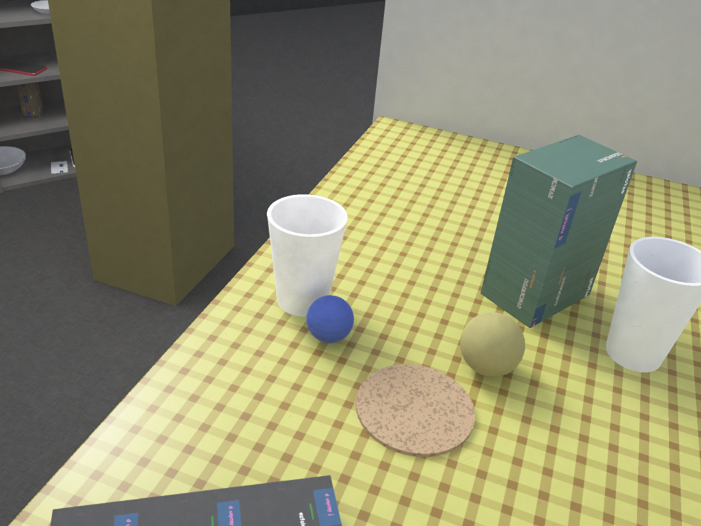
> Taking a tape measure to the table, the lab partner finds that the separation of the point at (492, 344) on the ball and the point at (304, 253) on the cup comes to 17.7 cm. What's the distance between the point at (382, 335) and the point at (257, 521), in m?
0.239 m
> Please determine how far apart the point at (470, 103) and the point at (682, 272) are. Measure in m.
0.468 m
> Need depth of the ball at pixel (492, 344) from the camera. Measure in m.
0.569 m
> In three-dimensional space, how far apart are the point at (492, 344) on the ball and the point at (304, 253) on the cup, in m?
0.177 m
